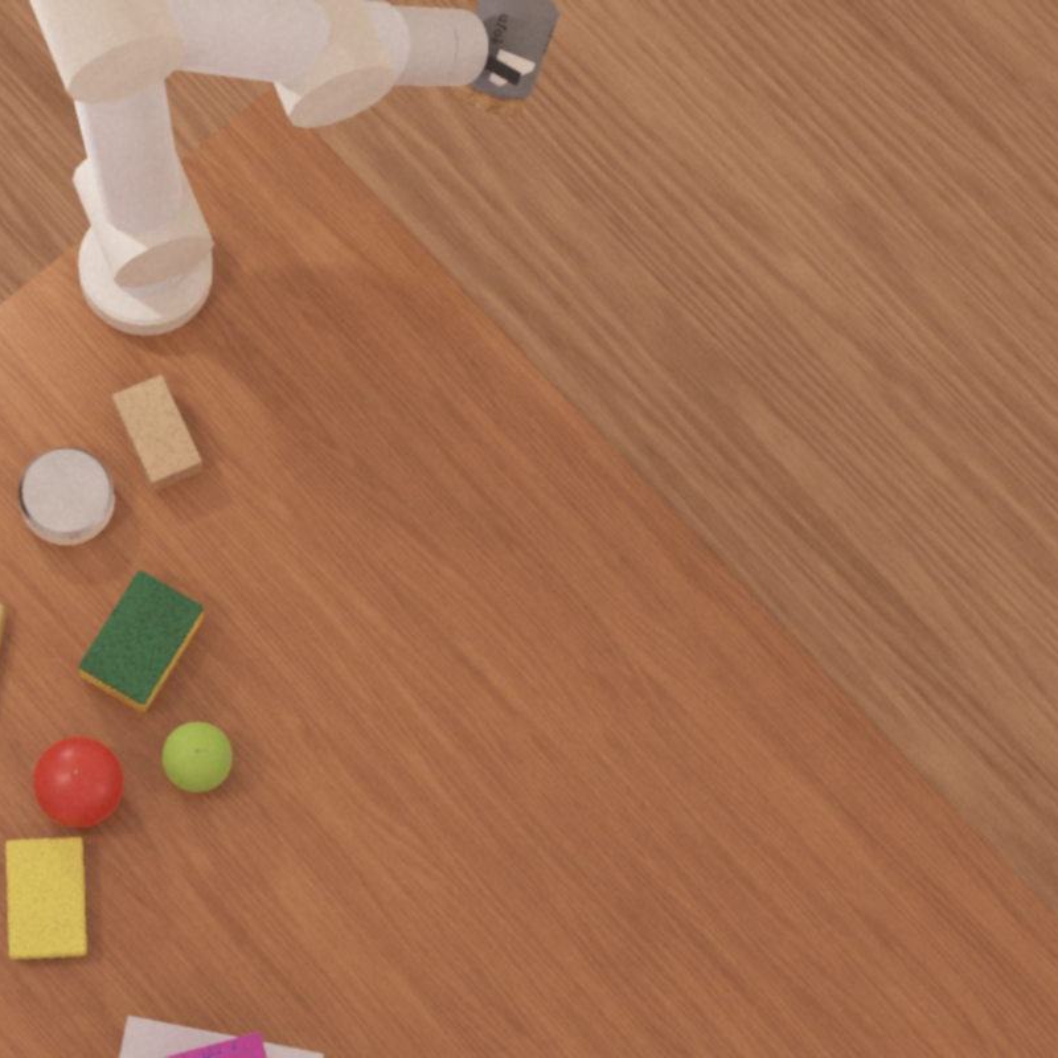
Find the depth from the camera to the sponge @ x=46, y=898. 245 centimeters
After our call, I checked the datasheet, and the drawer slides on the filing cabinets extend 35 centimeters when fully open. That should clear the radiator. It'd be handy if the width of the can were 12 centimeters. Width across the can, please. 8 centimeters
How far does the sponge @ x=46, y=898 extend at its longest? 10 centimeters
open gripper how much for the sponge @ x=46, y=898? 6 centimeters
